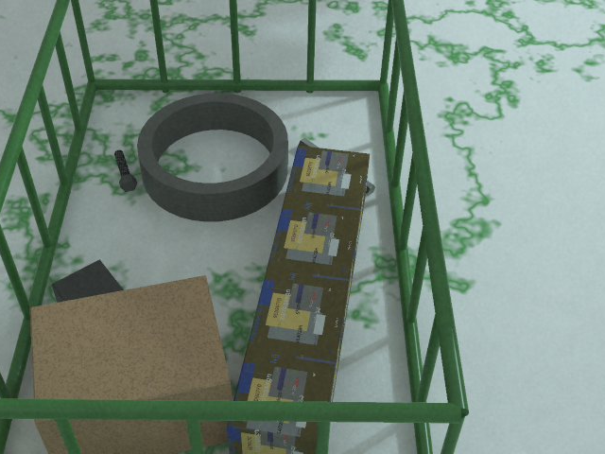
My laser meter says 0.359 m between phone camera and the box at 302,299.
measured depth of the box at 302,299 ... 0.359 m.
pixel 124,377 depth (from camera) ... 0.314 m.
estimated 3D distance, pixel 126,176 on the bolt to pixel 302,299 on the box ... 0.138 m.
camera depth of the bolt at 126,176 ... 0.442 m.
